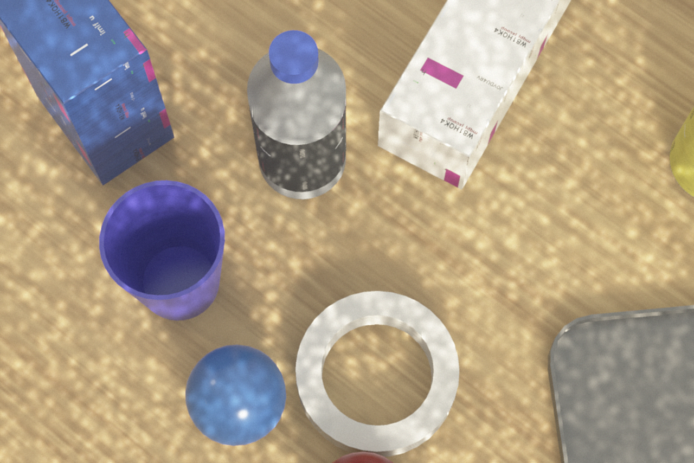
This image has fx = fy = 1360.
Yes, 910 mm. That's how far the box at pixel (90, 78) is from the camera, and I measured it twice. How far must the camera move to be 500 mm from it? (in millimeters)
410 mm
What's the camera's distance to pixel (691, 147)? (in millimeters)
996 mm
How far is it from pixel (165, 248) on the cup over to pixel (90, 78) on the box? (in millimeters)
169 mm
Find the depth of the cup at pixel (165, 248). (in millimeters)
1029 mm
